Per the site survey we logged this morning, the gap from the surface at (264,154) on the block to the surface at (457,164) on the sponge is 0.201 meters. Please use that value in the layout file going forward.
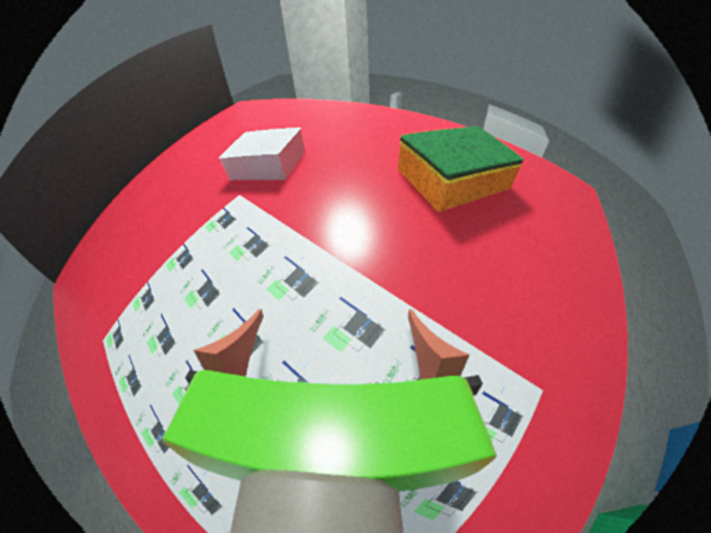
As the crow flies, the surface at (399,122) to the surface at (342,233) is 0.257 meters.
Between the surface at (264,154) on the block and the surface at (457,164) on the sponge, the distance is 0.201 meters.
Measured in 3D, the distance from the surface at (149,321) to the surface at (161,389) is 0.072 meters.
